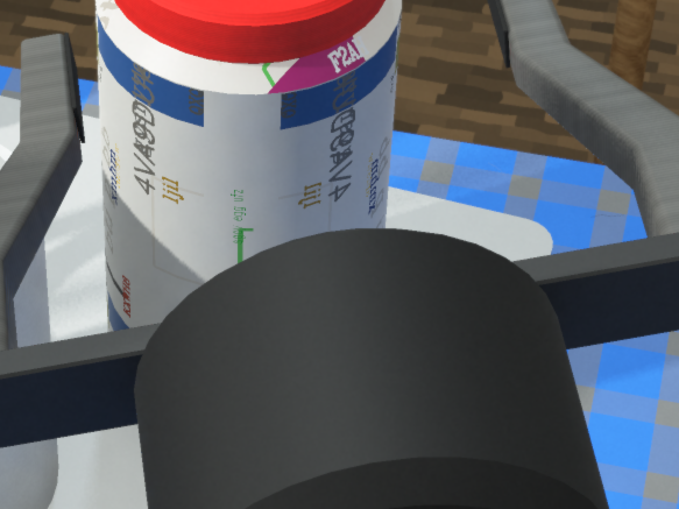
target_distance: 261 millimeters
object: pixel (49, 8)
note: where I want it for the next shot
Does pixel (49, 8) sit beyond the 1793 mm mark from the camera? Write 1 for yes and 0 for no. 1
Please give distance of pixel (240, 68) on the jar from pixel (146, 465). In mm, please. 200 mm.
